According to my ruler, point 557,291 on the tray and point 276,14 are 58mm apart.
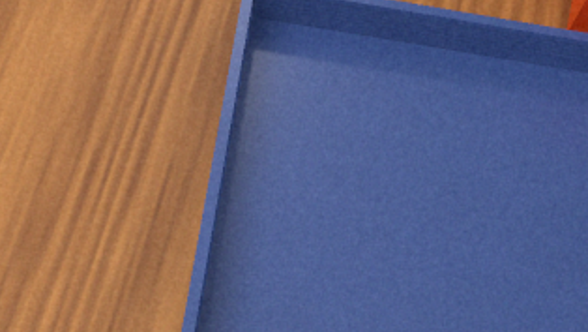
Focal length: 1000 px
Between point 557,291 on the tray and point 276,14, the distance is 58mm.
